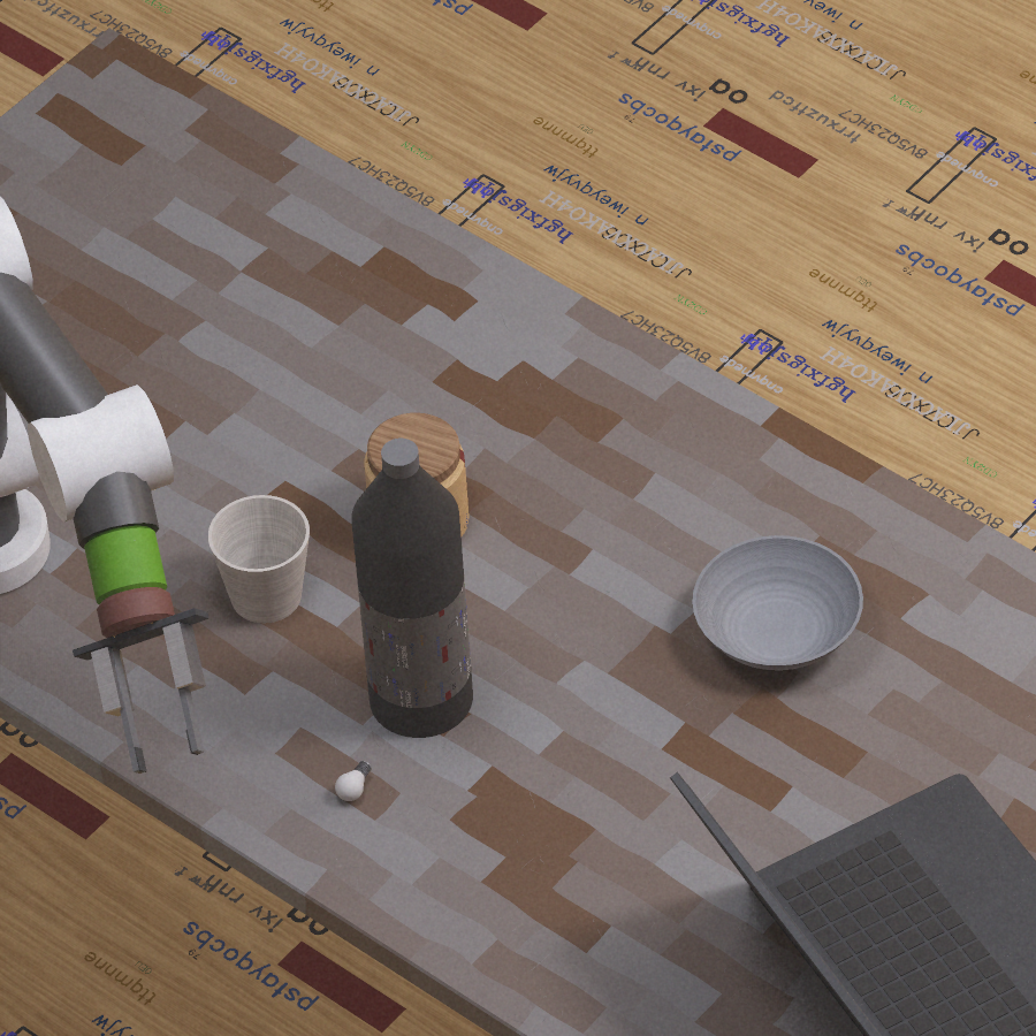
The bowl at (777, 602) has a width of 0.5 ft.
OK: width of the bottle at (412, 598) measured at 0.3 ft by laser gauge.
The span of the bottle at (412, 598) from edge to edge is 0.3 ft.
